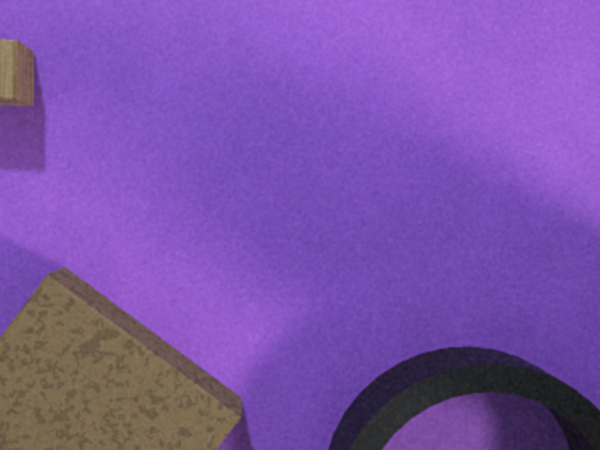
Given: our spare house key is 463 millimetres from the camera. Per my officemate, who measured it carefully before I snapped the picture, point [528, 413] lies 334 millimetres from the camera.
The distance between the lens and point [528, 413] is 334 millimetres.
